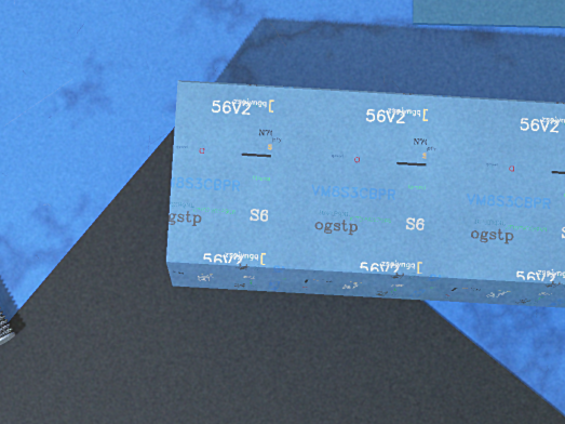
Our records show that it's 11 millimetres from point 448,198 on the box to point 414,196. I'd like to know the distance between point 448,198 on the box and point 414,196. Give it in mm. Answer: 11 millimetres
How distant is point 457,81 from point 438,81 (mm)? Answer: 7 millimetres
